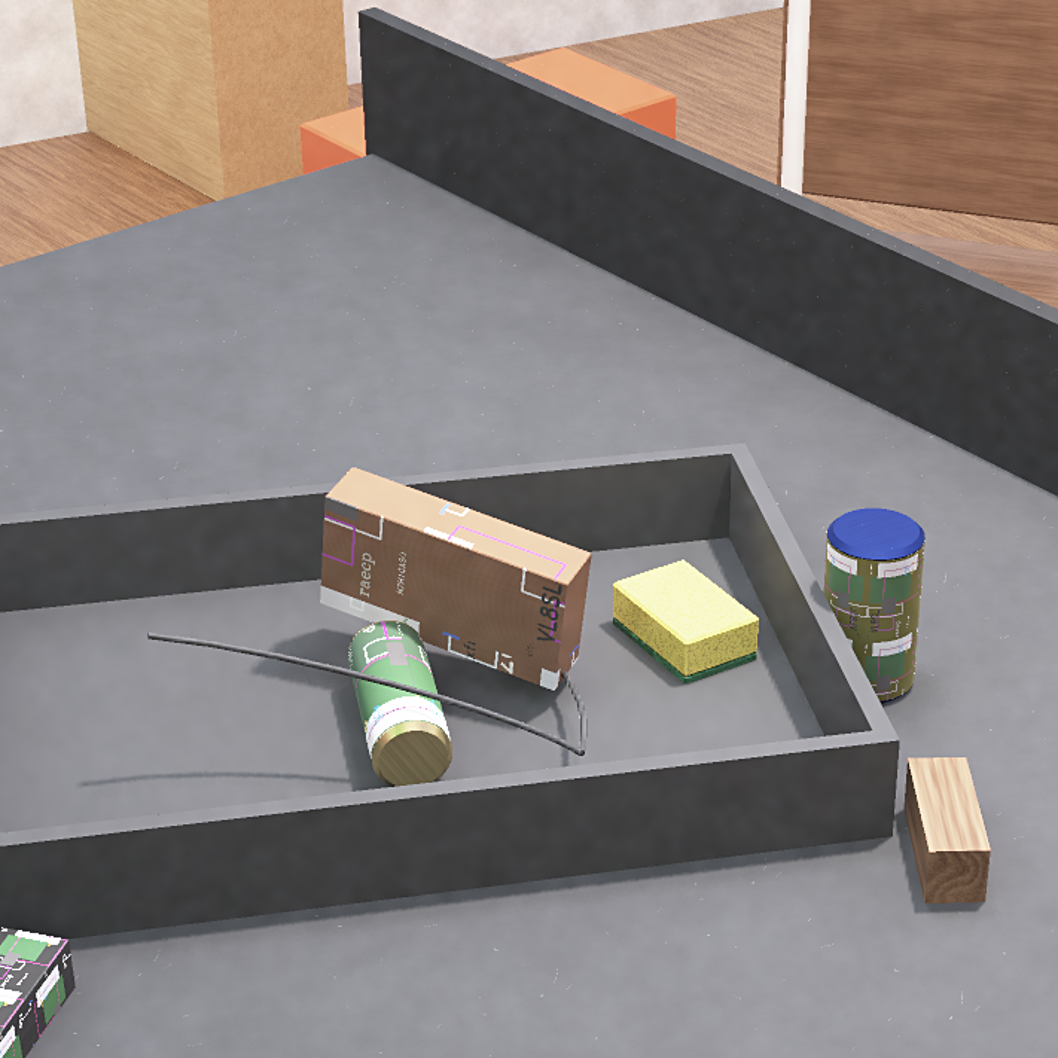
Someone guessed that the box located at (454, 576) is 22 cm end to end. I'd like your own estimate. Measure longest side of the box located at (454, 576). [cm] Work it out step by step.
Distance from the camera ≈ 181.1 cm
Edge pixels: (323, 531), (581, 625)
Size in pixels = √((581 − 323)² + (625 − 531)²) = 275 px
Focal length ≈ 2680 px
Real size = distance from the camera × size in pixels / focal length = 181.1 × 275 / 2680 = 18.6 cm
